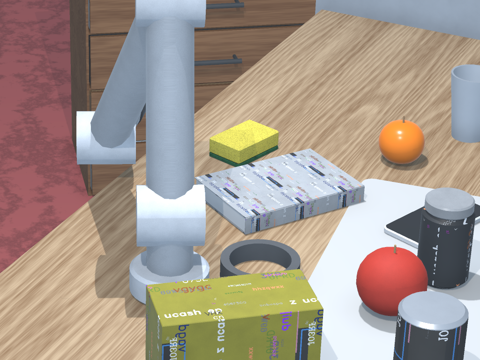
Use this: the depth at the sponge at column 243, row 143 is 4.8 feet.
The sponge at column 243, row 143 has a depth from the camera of 4.8 feet.
